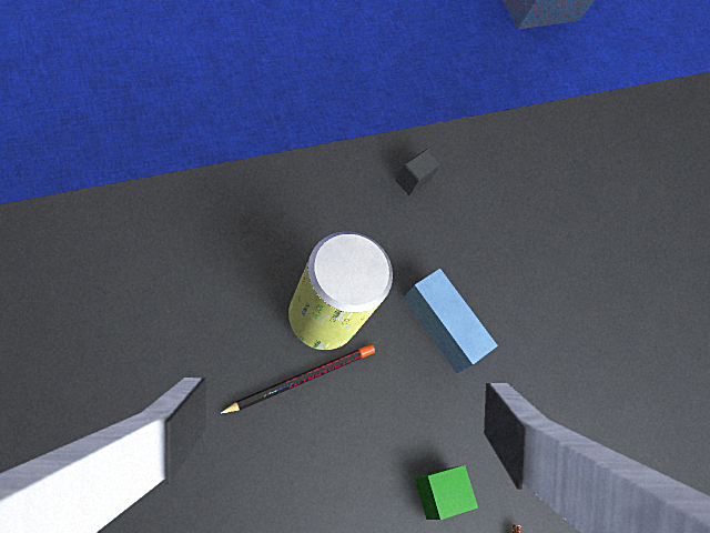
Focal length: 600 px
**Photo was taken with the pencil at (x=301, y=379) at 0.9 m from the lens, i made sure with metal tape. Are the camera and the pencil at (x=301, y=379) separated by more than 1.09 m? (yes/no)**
no

